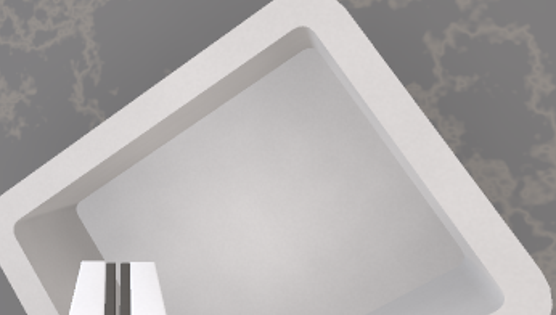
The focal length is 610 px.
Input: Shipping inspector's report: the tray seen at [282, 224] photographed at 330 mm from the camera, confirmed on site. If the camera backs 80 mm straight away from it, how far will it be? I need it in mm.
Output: Going by the figure you gave, it's 410 mm.
